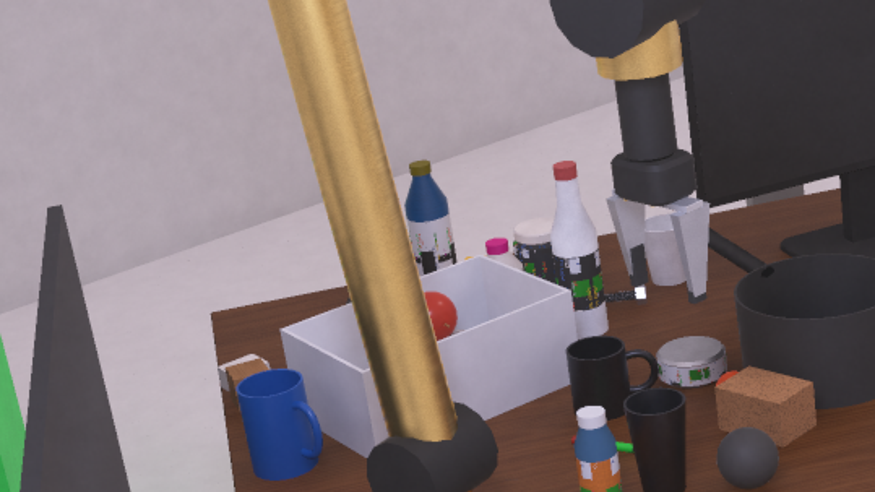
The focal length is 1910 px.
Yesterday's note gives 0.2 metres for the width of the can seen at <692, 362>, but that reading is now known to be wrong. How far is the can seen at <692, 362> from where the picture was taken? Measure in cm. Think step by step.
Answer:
Physical size ~ 8.2 cm
Edge pixels: (658, 362), (726, 362)
Size in pixels = 726 - 658 = 68 px
Depth = focal length * physical size / size in pixels = 1910 * 8.2 / 68 = 230.3 cm
